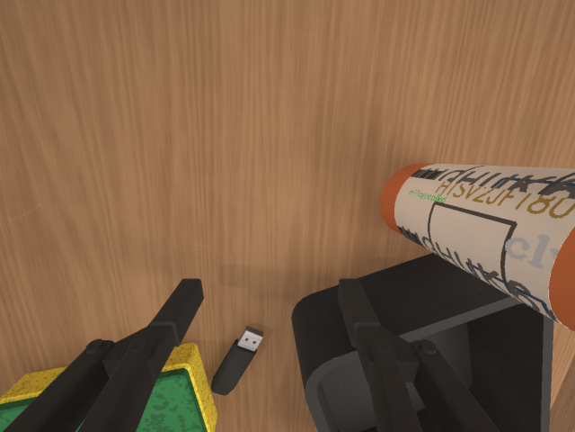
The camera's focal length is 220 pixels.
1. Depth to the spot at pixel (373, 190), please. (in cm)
12.9
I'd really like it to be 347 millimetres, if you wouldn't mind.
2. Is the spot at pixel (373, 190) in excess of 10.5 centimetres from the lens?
Yes
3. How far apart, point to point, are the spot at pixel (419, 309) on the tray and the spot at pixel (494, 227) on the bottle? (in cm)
5.8
